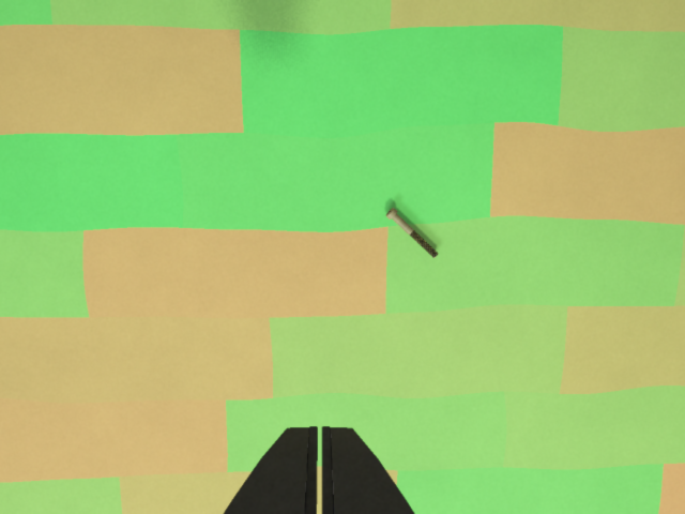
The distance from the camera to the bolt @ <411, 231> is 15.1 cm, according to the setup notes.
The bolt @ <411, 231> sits 15.1 cm from the camera.
